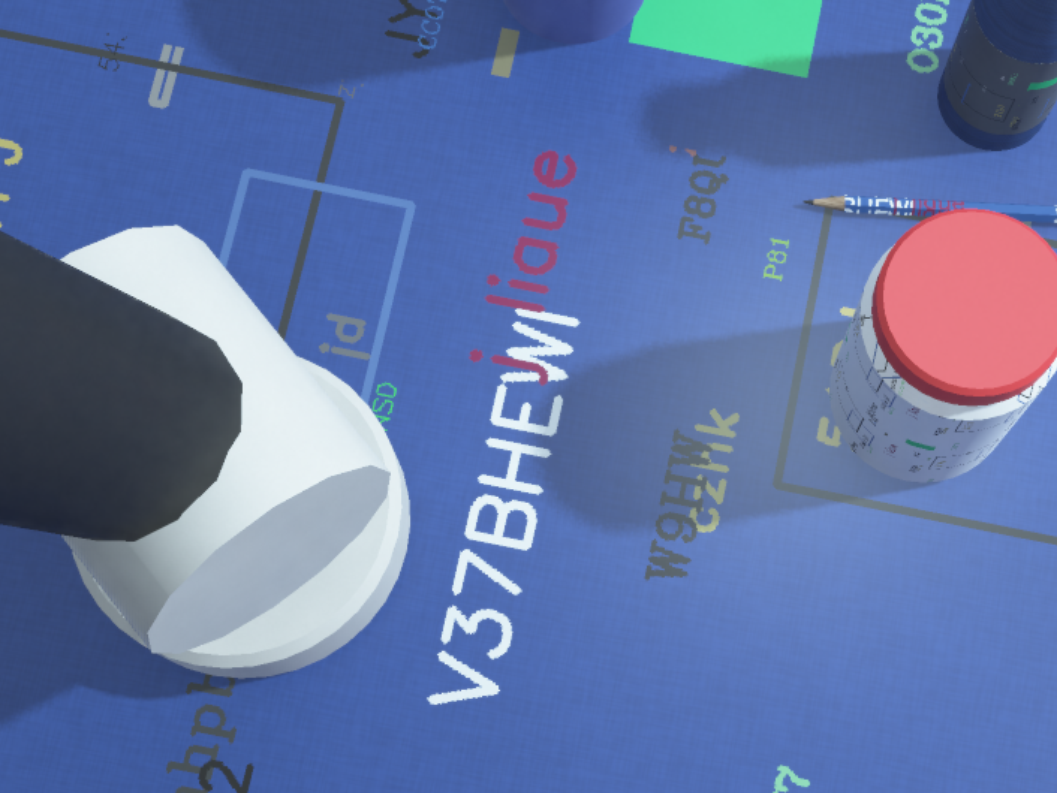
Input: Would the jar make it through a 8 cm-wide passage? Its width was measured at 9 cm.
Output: No
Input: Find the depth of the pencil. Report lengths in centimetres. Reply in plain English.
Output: Seen from the camera, the pencil lies at a depth of 89 cm.
